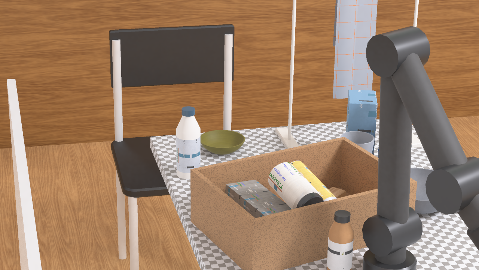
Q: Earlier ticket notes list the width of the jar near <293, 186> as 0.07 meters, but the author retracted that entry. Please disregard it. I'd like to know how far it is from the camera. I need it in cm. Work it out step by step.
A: Physical span ≈ 5.9 cm
Opposite edges: (283, 199), (305, 178)
Apparent span = √((305 - 283)² + (199 - 178)²) = 30 px
Focal length ≈ 1040 px
Depth = focal length · physical span / apparent span = 1040 · 5.9 / 30 = 204.5 cm
